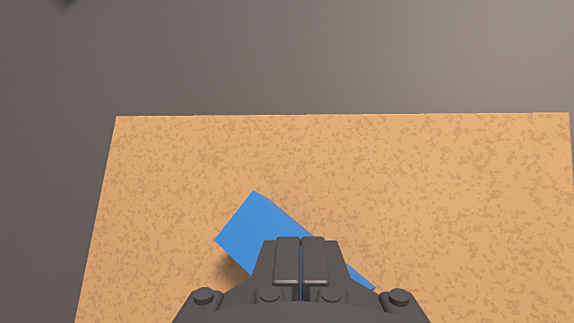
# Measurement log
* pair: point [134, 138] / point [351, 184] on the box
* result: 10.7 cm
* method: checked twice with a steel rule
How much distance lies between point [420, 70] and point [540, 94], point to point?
approx. 5.1 cm
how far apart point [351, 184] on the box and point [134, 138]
10.7 cm
